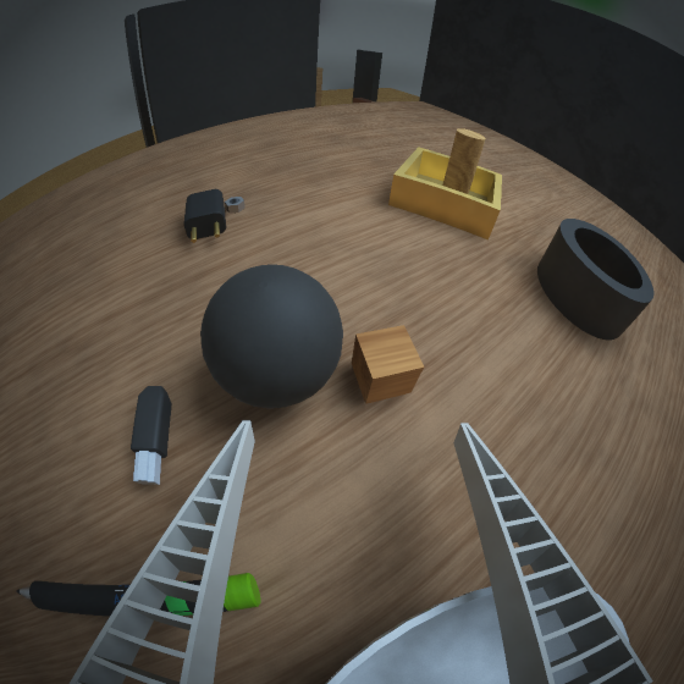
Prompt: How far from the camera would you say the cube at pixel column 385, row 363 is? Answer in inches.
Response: roughly 6.1in

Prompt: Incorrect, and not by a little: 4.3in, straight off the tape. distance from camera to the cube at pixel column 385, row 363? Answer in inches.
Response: 4.3in

